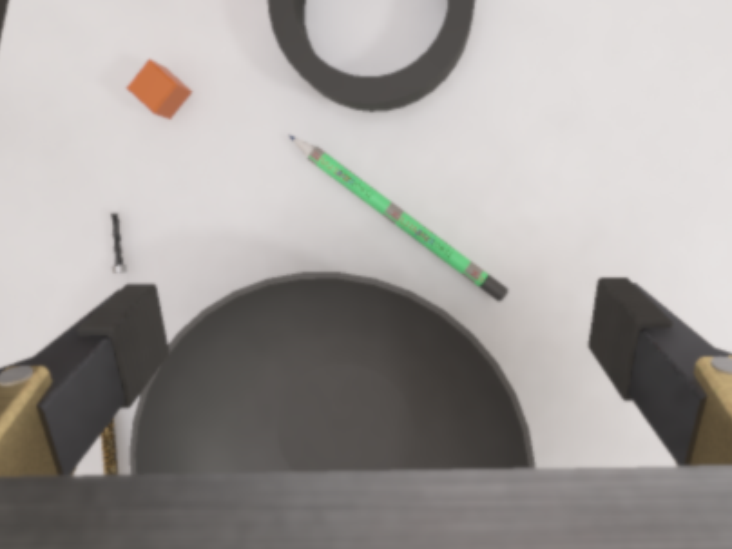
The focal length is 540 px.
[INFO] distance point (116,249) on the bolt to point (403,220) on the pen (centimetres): 16.3
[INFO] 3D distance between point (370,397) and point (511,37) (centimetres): 20.8
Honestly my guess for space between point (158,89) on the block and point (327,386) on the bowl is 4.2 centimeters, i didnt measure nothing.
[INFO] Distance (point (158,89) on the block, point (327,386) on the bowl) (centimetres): 18.2
